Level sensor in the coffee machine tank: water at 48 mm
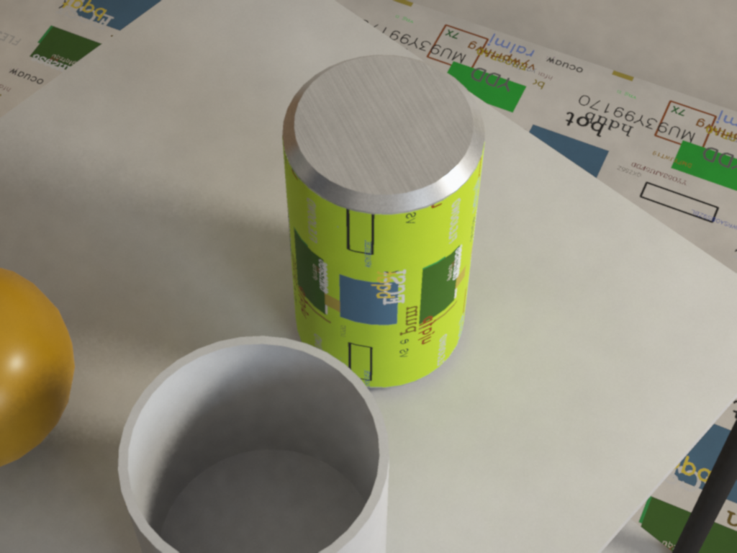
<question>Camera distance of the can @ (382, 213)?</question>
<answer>Roughly 440 mm.</answer>
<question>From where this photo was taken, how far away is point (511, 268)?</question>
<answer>Roughly 570 mm.</answer>
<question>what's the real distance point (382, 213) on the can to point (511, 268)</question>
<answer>Roughly 142 mm.</answer>
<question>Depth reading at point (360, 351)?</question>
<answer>Roughly 513 mm.</answer>
